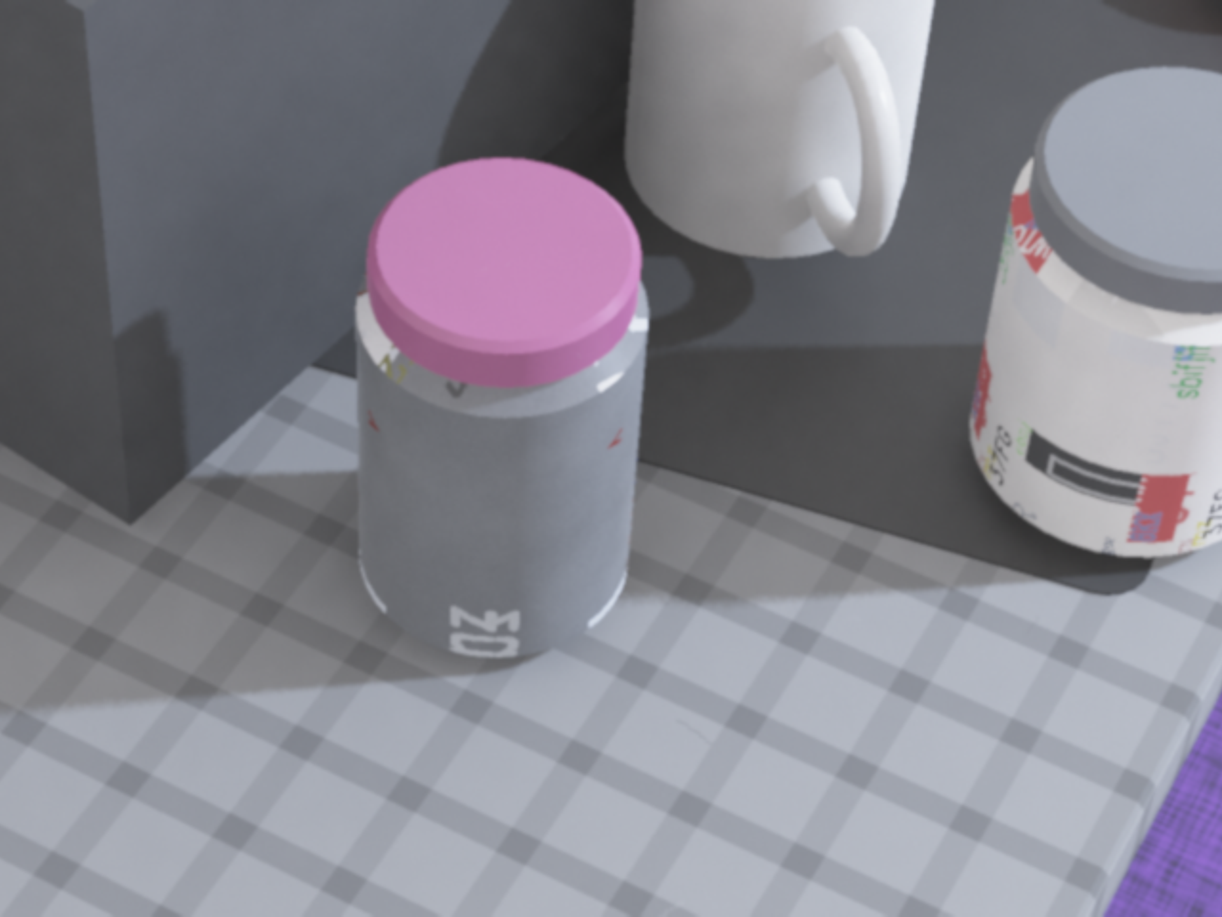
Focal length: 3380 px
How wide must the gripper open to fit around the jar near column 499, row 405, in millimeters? 65
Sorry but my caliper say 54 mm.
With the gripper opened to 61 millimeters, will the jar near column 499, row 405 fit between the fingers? Yes.
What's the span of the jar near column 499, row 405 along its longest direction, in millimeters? 102
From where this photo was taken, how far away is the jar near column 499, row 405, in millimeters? 624
